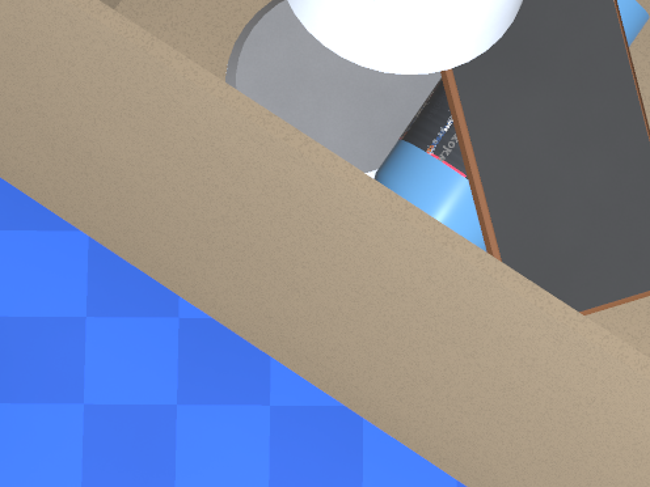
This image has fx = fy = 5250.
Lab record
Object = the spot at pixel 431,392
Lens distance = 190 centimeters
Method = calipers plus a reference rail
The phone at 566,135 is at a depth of 189 centimeters.
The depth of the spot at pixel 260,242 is 188 centimeters.
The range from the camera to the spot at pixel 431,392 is 190 centimeters.
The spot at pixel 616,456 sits 183 centimeters from the camera.
